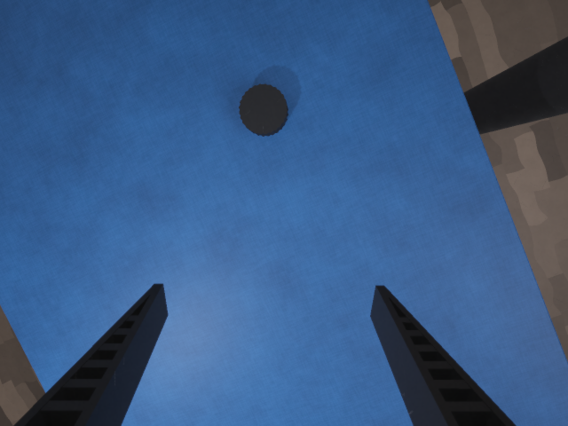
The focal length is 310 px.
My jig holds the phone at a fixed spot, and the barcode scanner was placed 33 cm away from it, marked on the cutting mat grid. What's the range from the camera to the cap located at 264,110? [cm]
32.3 cm
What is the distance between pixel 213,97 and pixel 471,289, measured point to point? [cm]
35.8 cm
